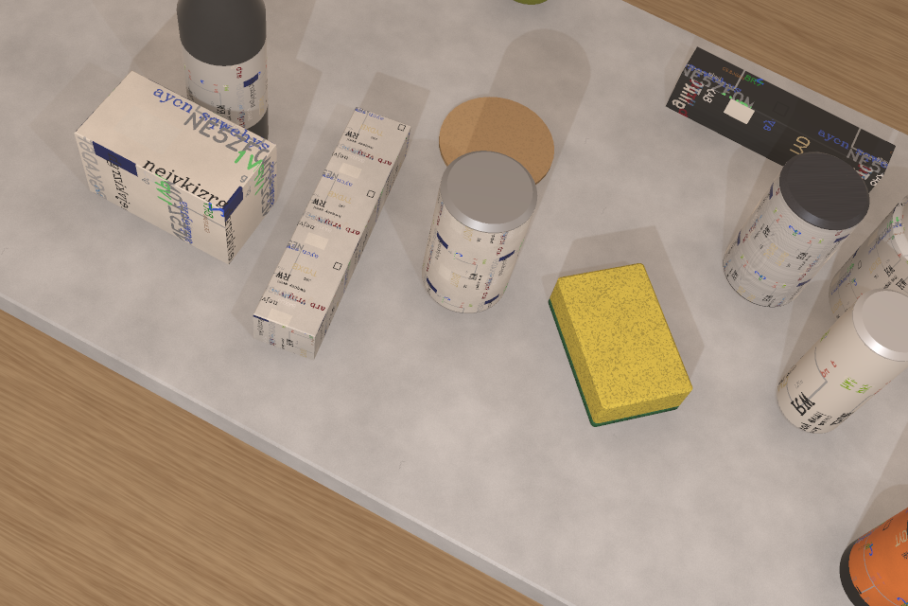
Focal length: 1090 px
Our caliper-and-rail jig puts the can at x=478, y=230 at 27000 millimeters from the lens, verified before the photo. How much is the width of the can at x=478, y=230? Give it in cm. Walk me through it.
27000 millimeters can't be right, so I'll go by the picture.
Distance ≈ 73.9 cm
Opposite edges: (433, 217), (520, 246)
Size in pixels = √((520 − 433)² + (246 − 217)²) = 92 px
True size = distance × size in pixels / focal length = 73.9 × 92 / 1090 = 6.2 cm
